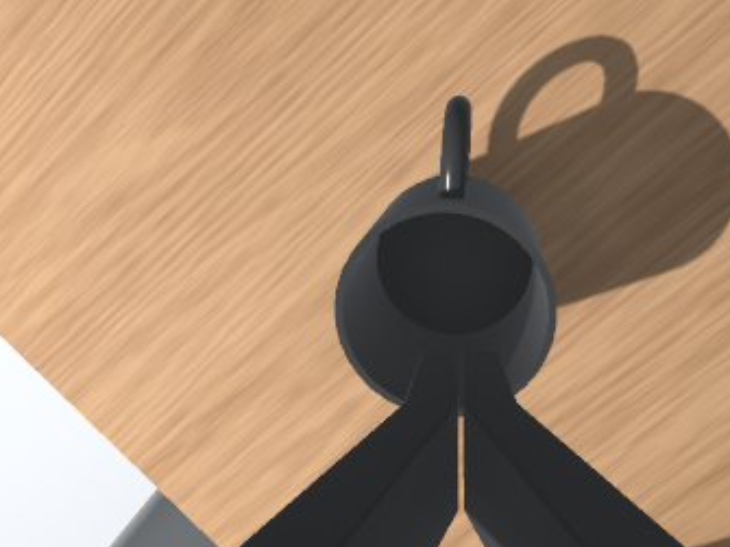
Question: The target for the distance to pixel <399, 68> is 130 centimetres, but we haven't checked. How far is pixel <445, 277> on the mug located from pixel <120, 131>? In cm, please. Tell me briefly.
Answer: About 16.9 centimetres, straight-line.

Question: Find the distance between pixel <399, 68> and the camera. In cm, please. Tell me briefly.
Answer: I'd say 31.3 centimetres.

